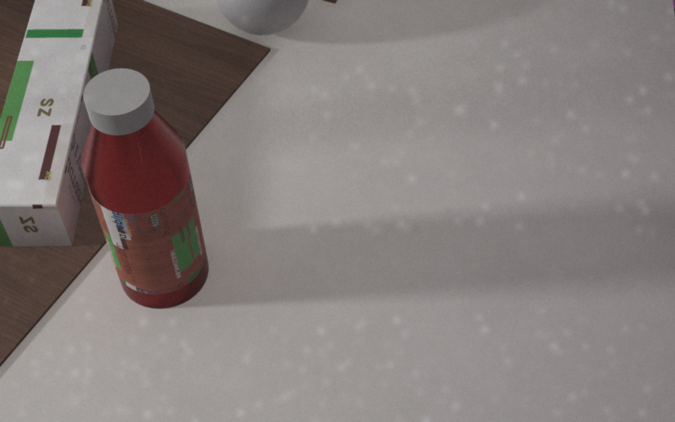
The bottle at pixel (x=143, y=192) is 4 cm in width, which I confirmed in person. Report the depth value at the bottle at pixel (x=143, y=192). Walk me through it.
Actual span = 4.0 cm (given)
Edge pixels: (93, 204), (189, 172)
Span in pixels = √((189 - 93)² + (204 - 172)²) = 101 px
Focal length ≈ 940 px
Depth = focal length · actual span / span in pixels = 940 · 4.0 / 101 = 37.2 cm
